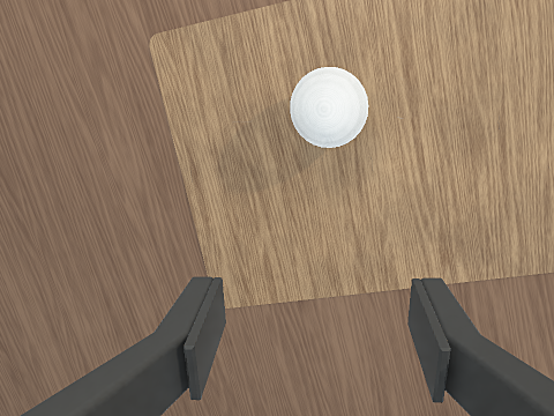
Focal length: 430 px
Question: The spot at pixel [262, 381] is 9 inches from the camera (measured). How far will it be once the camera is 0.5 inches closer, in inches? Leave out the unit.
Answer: 8.5

